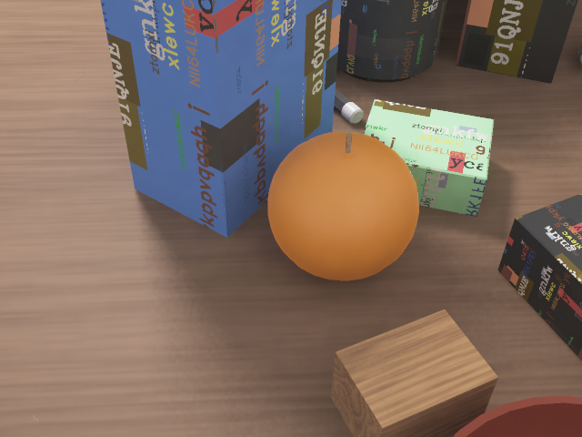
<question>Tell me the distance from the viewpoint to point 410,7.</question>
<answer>roughly 42 cm</answer>
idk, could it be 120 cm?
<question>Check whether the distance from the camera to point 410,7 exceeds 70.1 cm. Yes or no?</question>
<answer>no</answer>
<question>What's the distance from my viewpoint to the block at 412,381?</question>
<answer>roughly 26.2 cm</answer>
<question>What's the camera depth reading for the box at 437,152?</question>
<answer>roughly 36.7 cm</answer>
